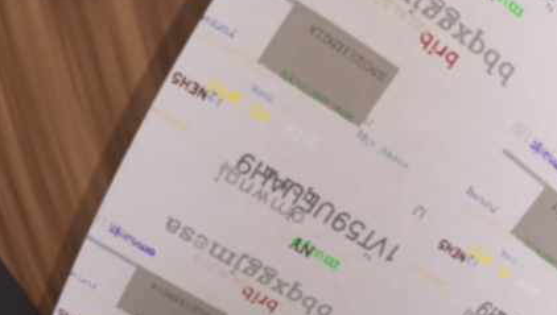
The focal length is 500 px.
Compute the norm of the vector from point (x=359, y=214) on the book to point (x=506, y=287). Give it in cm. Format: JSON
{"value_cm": 4.9}
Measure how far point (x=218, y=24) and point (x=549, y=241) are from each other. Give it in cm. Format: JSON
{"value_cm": 10.3}
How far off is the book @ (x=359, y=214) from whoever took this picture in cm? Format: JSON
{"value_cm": 12.1}
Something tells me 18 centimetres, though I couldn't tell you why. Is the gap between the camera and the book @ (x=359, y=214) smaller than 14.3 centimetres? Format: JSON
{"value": true}
